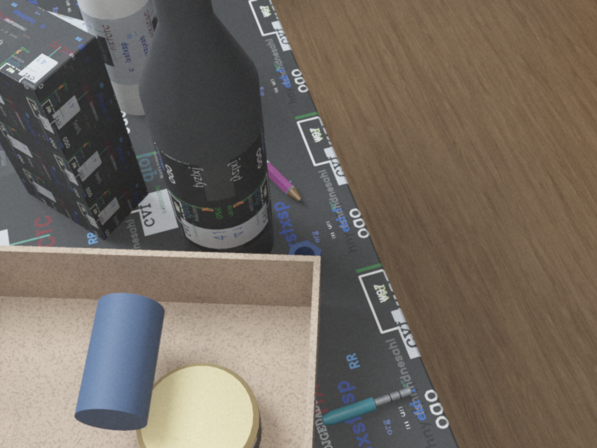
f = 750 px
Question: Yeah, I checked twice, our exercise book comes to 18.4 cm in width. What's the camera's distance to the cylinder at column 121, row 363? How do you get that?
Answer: True size: about 4.6 cm
Opposite edges: (87, 356), (156, 367)
Size in pixels = sqrt((156 - 87)^2 + (367 - 356)^2) = 70 px
Depth = focal length * true size / size in pixels = 750 * 4.6 / 70 = 49.3 cm
